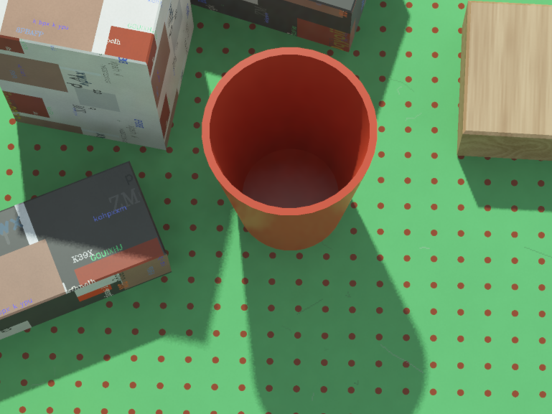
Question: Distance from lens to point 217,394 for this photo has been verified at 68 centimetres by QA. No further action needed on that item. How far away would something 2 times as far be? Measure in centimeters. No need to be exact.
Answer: 136 centimetres

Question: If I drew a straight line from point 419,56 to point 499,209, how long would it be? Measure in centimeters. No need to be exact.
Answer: 6 centimetres

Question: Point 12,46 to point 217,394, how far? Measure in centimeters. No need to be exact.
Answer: 14 centimetres

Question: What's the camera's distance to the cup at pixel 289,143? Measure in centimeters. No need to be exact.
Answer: 69 centimetres

